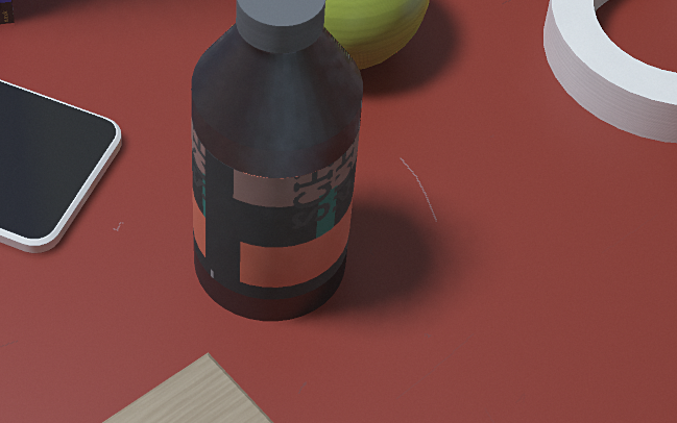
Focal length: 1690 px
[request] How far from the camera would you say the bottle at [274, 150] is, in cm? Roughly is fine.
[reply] The bottle at [274, 150] is at a depth of 58cm.
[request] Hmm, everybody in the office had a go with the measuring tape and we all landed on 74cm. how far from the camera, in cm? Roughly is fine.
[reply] The distance from the camera to the bottle at [274, 150] is 74cm.
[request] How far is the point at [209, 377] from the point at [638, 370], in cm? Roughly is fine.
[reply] Straight-line distance, the point at [209, 377] to the point at [638, 370]: 21cm.
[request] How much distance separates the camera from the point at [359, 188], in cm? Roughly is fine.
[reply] The camera is separated from the point at [359, 188] by 90cm.
